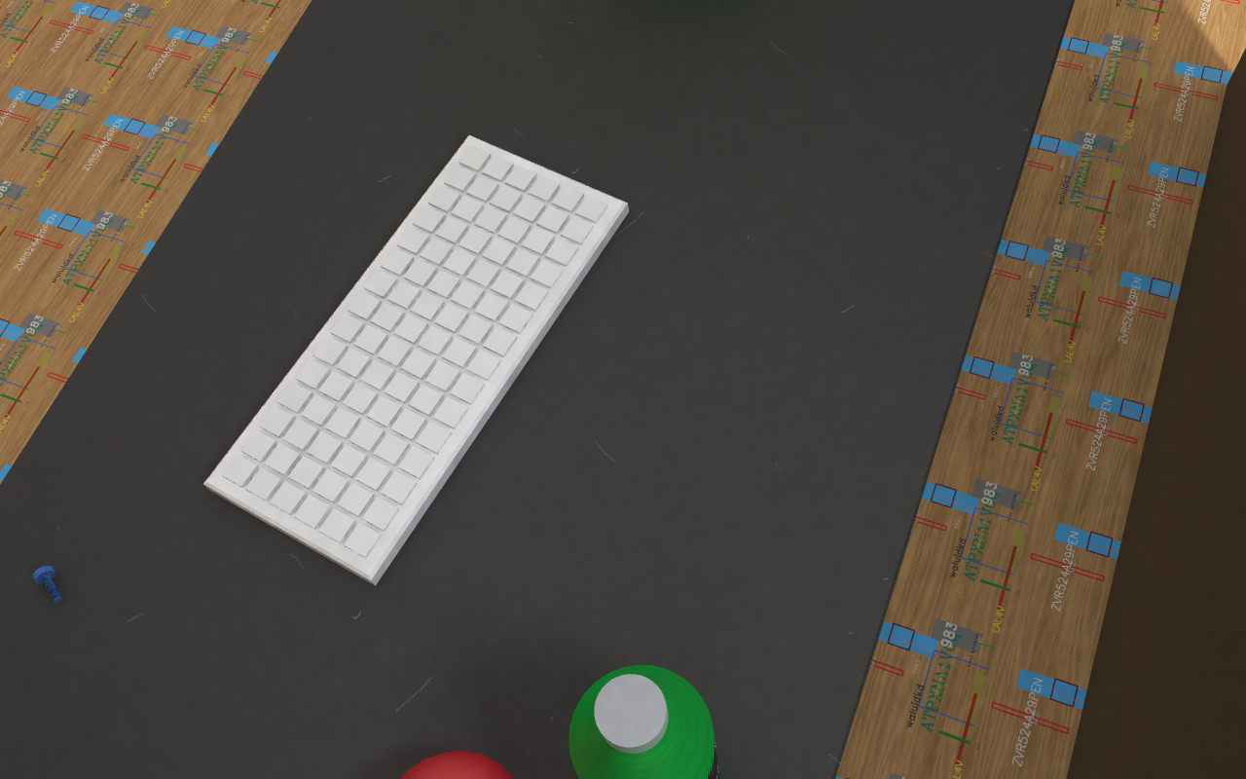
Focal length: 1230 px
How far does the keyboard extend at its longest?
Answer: Approximately 30 cm
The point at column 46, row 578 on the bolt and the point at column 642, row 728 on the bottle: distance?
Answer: Approximately 43 cm
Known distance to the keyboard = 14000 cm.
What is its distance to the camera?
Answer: 14000 cm can't be right. It looks like about 78 cm.
